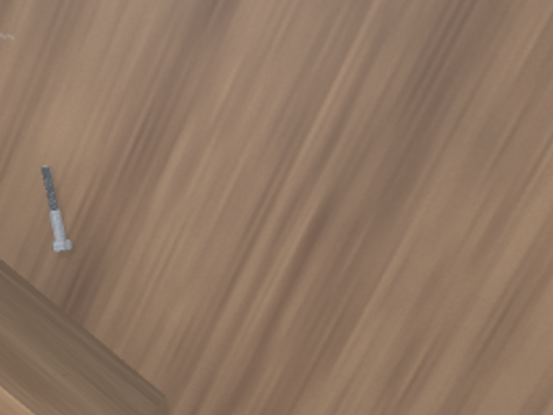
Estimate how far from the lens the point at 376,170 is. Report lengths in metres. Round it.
0.21 meters.
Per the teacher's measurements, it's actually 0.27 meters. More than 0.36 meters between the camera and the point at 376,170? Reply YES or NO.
NO.
